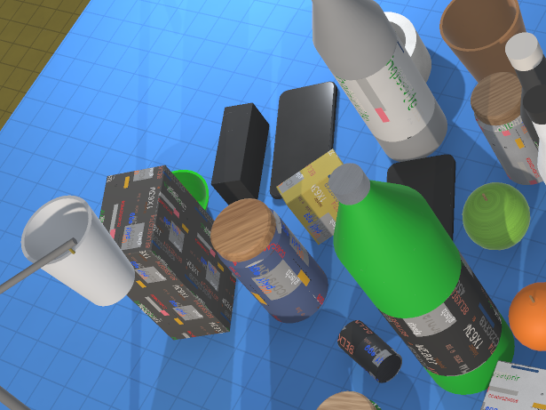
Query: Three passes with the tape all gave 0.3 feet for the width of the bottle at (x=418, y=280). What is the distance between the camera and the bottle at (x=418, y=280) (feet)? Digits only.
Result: 4.4
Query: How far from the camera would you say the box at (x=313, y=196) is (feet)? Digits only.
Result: 5.4
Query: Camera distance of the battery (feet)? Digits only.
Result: 5.1
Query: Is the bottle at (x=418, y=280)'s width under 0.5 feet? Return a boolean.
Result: true
